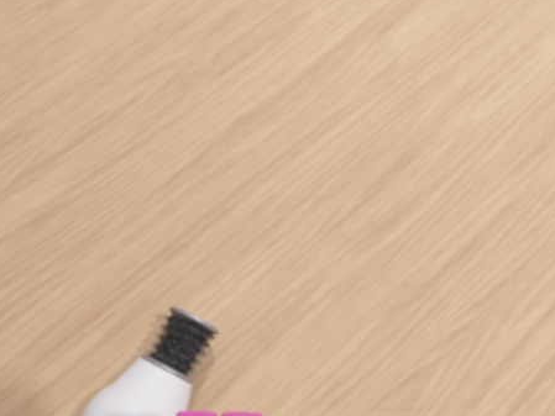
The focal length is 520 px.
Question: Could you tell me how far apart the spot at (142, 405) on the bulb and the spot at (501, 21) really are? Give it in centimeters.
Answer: approx. 29.6 centimeters

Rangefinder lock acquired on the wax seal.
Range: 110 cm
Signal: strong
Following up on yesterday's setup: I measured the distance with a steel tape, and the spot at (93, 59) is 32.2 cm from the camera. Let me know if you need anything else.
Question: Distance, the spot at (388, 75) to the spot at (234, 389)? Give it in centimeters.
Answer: approx. 19.7 centimeters

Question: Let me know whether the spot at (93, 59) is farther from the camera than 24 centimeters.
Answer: yes

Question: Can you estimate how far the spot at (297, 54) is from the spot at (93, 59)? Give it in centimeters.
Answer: approx. 12.4 centimeters

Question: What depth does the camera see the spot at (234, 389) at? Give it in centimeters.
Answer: approx. 24.1 centimeters

